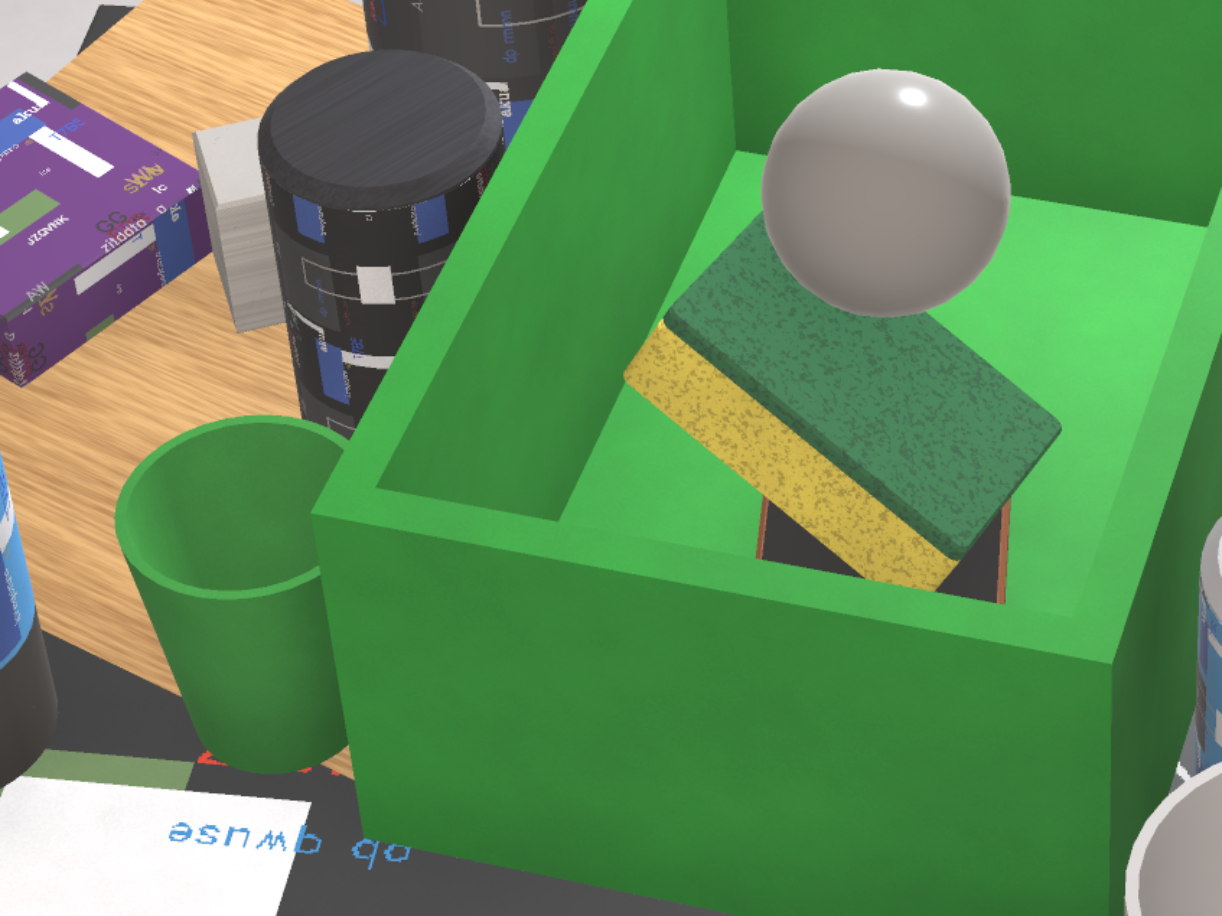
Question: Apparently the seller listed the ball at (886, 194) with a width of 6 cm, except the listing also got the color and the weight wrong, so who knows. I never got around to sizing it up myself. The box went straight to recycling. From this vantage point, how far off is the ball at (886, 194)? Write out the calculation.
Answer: Physical size ≈ 6.5 cm
Endpoints: (775, 248), (995, 138)
Apparent size = √((995 - 775)² + (248 - 138)²) = 246 px
Focal length ≈ 4220 px
Distance from the camera = focal length · physical size / apparent size = 4220 · 6.5 / 246 = 111.5 cm
